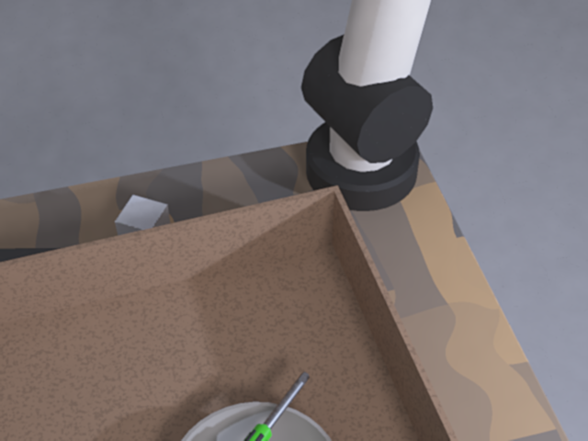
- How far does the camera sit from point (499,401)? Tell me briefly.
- In camera coordinates, point (499,401) has a depth of 78.6 centimetres.
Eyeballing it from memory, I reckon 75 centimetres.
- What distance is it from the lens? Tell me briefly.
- The camera depth at point (499,401) is 78.6 centimetres.
